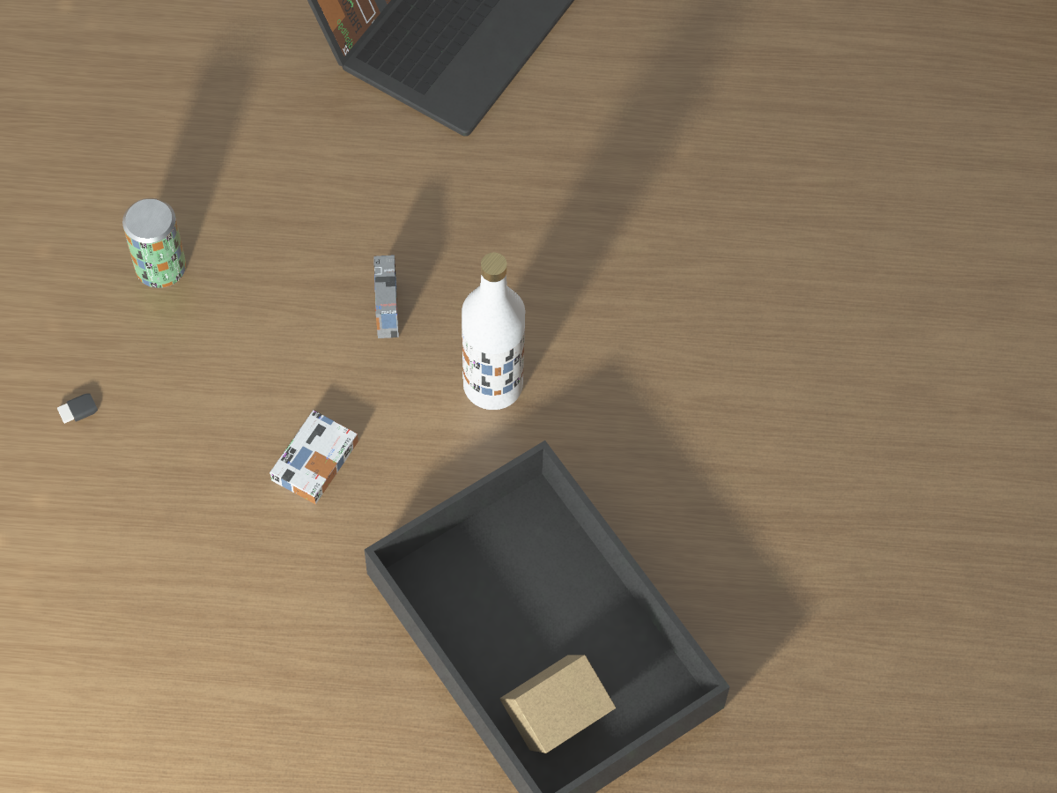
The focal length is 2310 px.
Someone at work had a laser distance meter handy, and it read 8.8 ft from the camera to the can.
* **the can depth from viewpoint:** 8.8 ft.
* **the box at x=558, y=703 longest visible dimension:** 0.3 ft.
